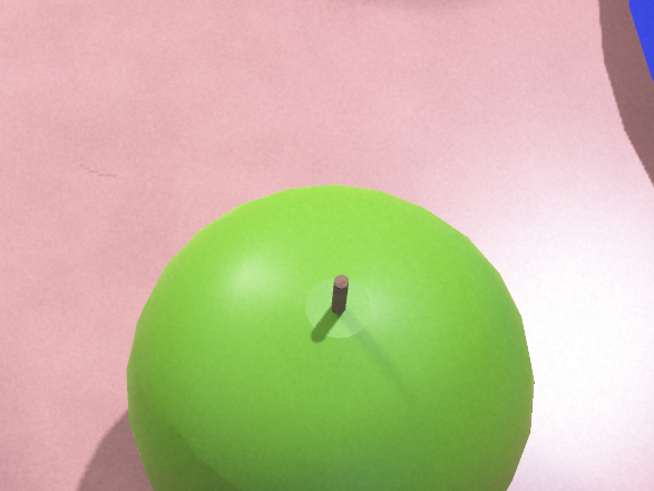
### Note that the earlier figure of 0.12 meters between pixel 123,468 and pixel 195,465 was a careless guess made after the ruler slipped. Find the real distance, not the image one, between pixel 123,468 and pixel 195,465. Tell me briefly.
Estimated: 0.063 meters.

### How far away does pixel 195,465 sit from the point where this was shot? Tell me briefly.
Somewhere near 0.223 meters.

